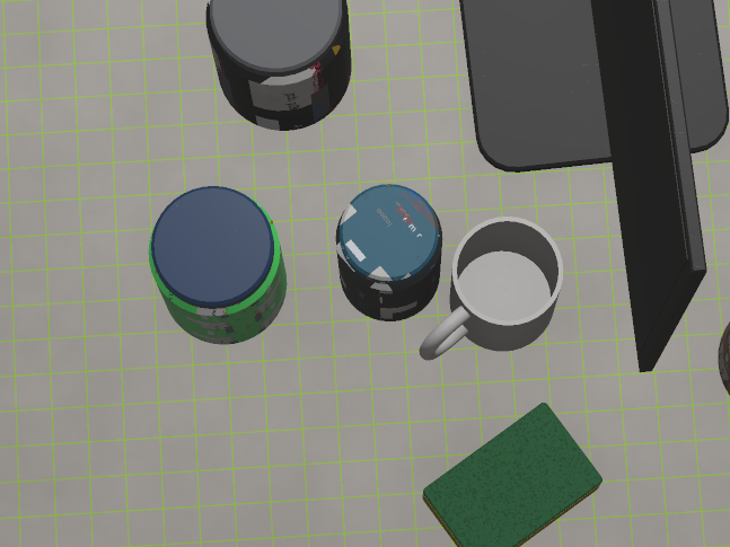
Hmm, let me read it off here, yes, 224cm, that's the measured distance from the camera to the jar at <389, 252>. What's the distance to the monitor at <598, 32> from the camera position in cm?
232
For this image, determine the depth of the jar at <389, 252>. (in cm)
224
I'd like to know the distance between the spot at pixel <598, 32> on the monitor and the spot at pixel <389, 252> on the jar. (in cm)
27
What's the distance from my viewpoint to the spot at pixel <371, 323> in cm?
241
